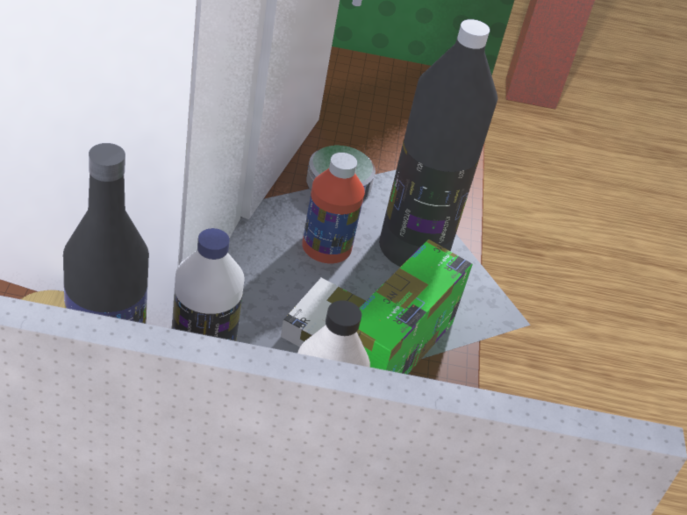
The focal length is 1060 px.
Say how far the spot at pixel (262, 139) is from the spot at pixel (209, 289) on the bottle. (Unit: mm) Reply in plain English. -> Close to 263 mm.
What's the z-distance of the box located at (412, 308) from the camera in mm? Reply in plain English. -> It's 1083 mm away.
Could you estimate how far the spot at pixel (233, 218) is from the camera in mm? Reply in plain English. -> Maybe 1246 mm.
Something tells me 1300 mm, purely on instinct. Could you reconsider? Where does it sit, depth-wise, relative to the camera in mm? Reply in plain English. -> Approximately 1246 mm.
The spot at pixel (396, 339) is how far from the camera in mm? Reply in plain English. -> Roughly 1047 mm.
